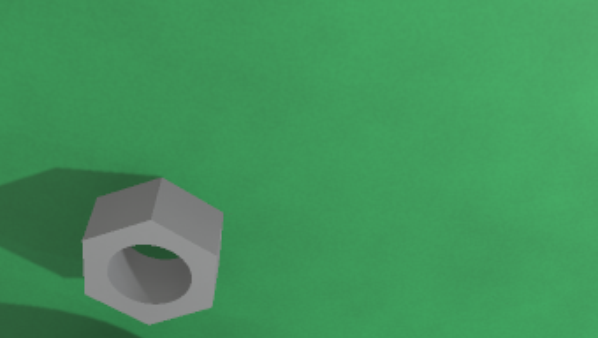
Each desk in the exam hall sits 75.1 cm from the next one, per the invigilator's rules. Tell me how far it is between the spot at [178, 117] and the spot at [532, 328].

9.8 cm

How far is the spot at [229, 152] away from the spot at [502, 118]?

5.4 cm

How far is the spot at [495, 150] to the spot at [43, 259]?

10 cm

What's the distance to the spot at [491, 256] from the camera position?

18.5 cm

